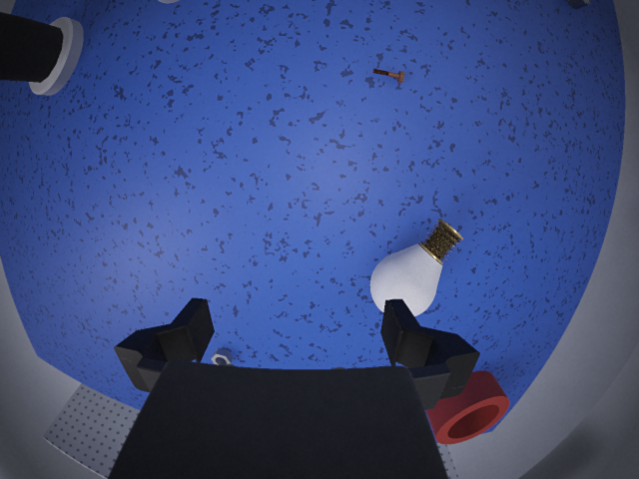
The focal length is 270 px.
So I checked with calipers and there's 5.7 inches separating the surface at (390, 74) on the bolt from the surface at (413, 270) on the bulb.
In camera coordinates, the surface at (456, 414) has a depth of 9.3 inches.
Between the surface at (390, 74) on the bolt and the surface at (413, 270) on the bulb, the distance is 5.7 inches.
